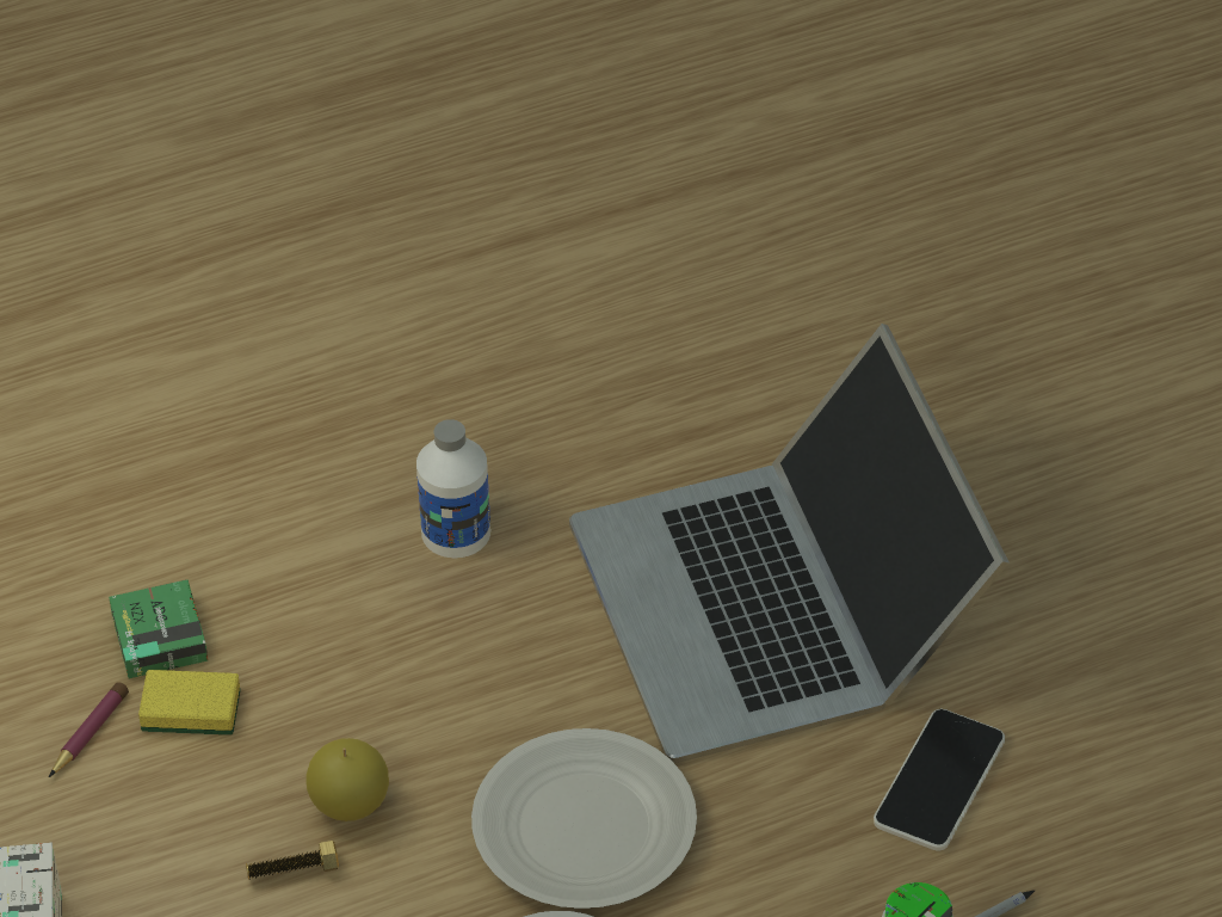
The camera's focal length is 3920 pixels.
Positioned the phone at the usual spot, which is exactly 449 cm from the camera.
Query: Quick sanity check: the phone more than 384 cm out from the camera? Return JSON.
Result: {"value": true}
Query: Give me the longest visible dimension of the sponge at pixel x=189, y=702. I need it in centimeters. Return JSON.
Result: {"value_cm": 11}
